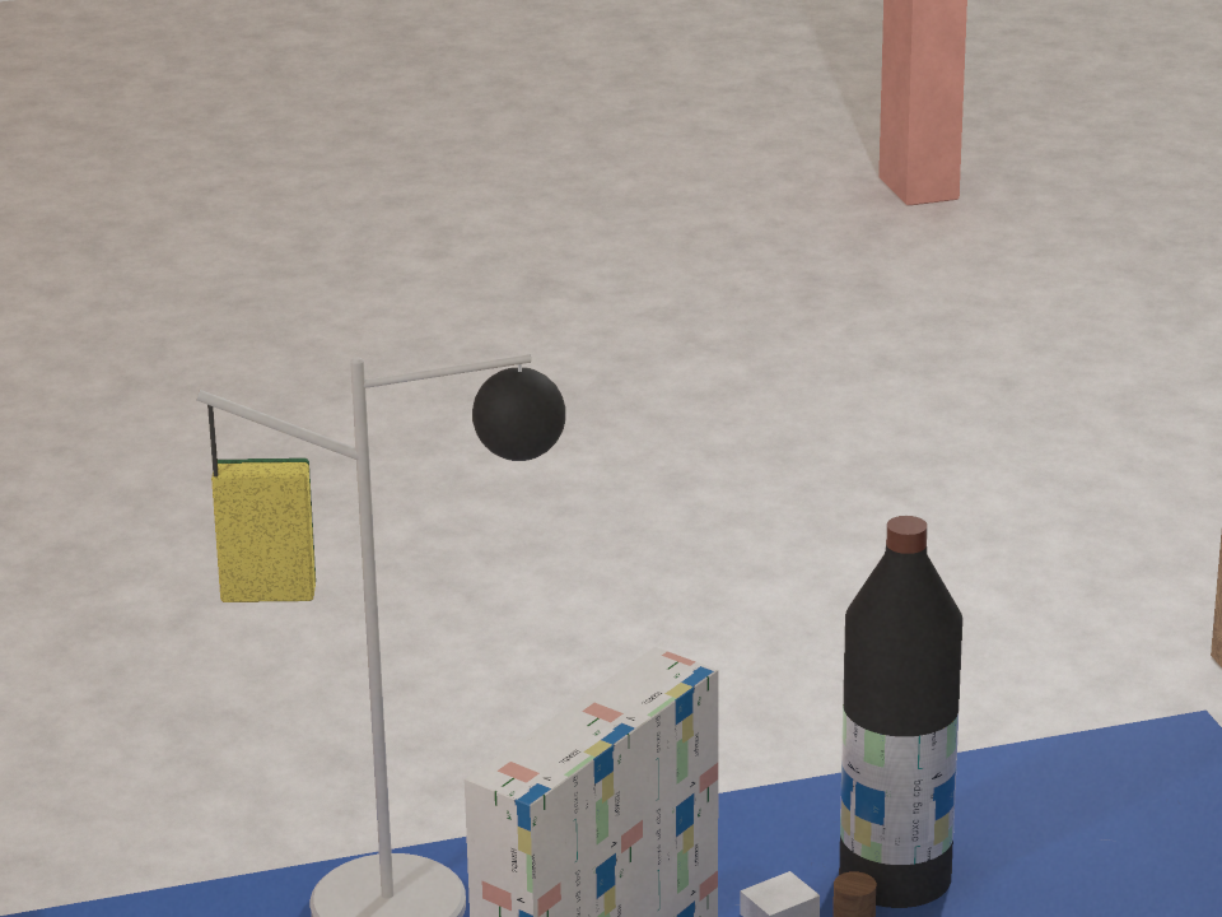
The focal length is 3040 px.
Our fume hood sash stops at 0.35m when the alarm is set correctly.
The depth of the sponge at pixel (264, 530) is 2.2m.
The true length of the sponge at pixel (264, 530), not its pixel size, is 0.11m.
